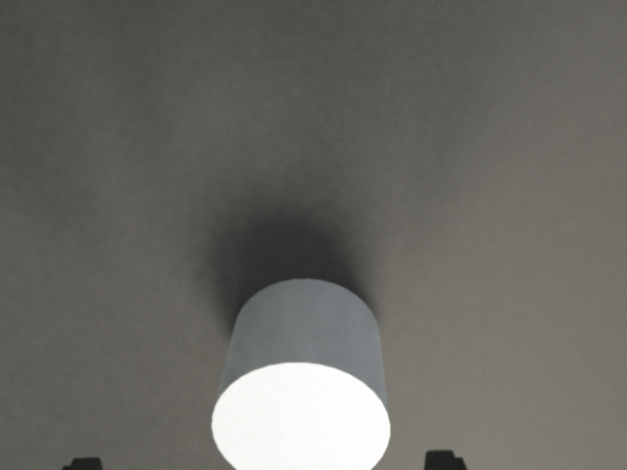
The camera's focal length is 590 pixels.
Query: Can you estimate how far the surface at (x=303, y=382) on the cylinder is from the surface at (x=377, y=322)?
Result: 4.6 cm
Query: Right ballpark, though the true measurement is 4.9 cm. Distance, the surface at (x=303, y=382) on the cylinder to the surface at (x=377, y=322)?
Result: 4.9 cm
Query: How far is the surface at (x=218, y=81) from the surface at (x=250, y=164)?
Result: 2.6 cm
